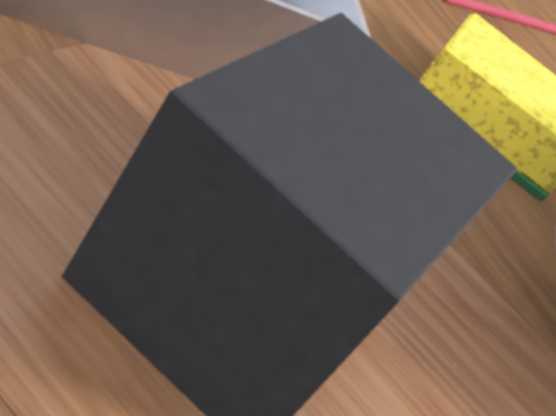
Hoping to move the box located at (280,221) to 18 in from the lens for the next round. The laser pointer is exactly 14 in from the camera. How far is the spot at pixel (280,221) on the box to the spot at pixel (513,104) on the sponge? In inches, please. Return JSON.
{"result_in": 10.2}
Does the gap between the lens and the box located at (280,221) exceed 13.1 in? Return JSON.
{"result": false}
